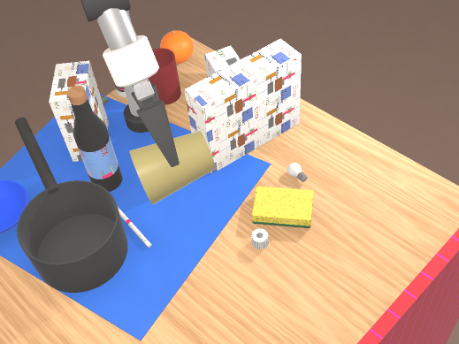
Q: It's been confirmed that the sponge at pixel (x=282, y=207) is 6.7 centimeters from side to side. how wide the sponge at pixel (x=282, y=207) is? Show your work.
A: Physical size = 6.7 cm (as stated)
There's nothing to calculate: the width is 6.7 cm.
